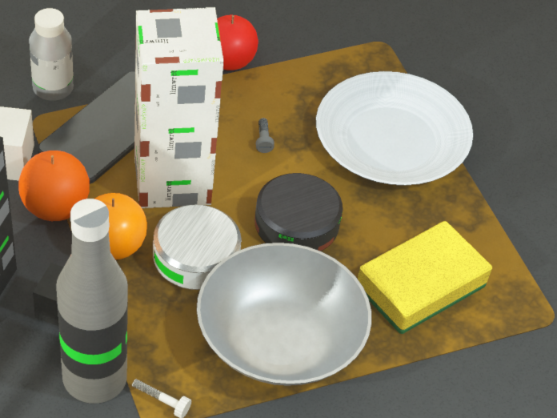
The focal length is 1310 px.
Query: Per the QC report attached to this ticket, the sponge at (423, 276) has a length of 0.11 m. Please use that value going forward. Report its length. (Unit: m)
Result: 0.11
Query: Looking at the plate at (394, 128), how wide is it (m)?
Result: 0.16
